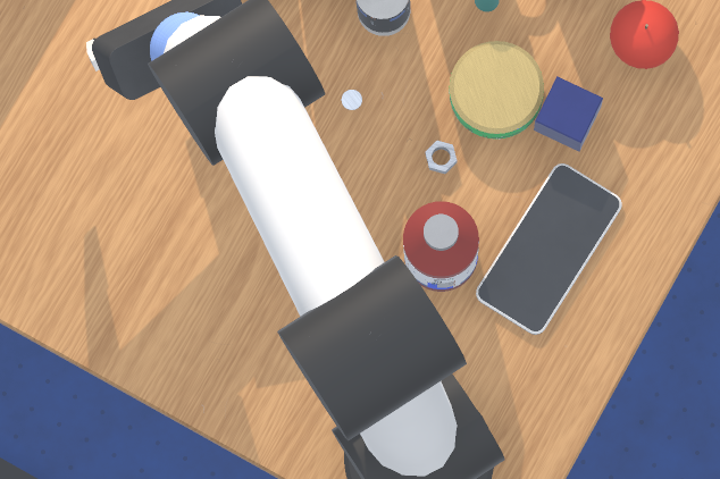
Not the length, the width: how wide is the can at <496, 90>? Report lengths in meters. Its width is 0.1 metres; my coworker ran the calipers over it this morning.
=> 0.1 metres
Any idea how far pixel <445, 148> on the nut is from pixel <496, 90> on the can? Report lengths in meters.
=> 0.08 metres
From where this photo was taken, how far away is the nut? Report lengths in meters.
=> The depth is 3.65 metres.
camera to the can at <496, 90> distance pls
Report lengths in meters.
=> 3.64 metres from the camera.
